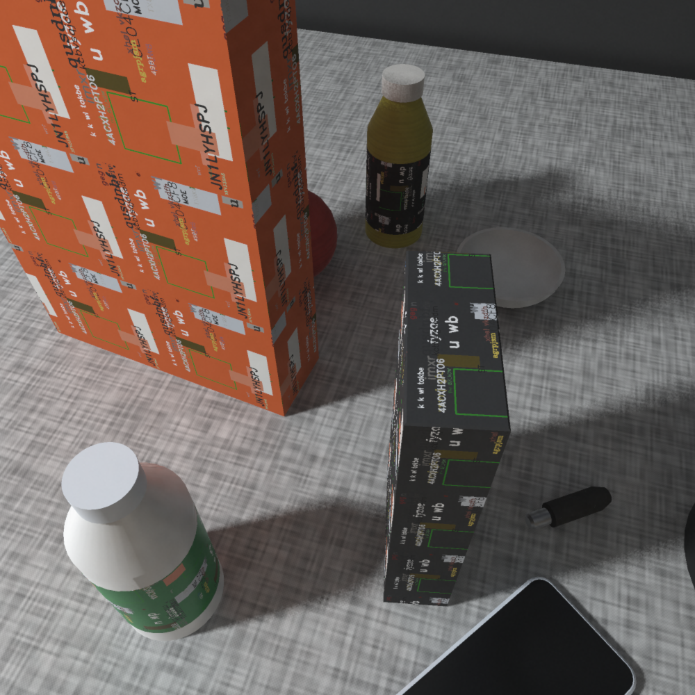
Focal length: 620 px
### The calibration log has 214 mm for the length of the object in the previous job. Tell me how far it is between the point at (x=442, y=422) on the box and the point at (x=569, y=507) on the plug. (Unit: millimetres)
200 mm

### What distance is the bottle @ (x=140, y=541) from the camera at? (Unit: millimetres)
260 mm

